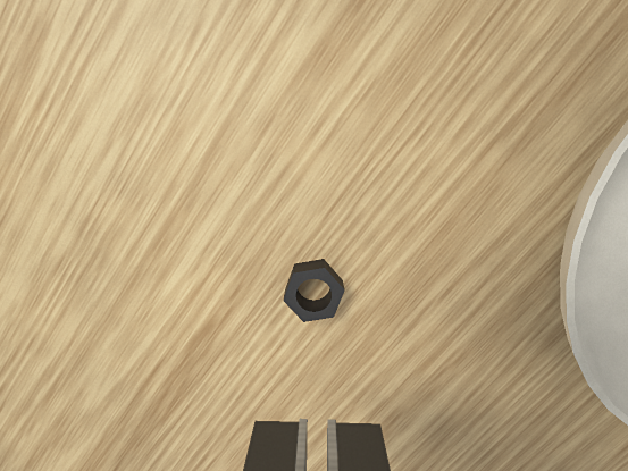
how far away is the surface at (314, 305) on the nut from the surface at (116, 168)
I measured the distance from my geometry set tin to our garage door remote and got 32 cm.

11.3 cm.

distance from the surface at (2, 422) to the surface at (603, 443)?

34.7 cm.

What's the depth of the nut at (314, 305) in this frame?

18.4 cm.

